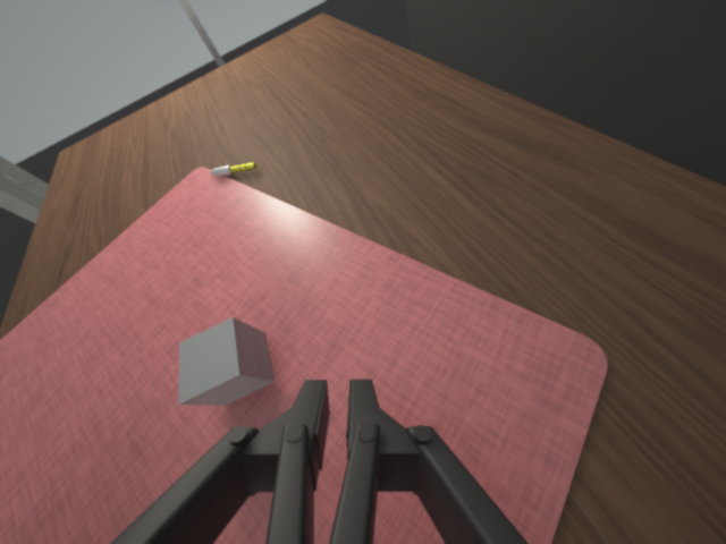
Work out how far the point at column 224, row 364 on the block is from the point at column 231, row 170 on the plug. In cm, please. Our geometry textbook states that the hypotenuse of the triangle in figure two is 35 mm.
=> 22.4 centimetres
